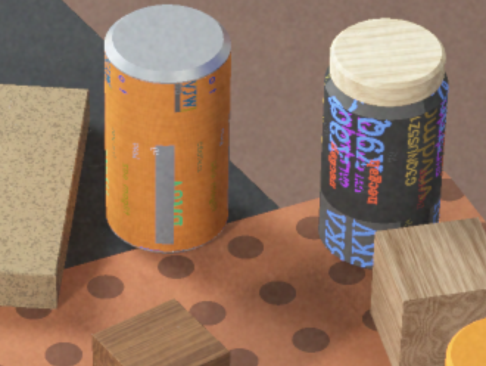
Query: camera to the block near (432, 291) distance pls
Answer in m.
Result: 1.73 metres.
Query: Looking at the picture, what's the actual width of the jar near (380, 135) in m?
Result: 0.06 metres.
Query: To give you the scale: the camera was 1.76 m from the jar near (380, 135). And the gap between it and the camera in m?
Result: 1.76 metres.
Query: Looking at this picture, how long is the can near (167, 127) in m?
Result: 0.13 metres.
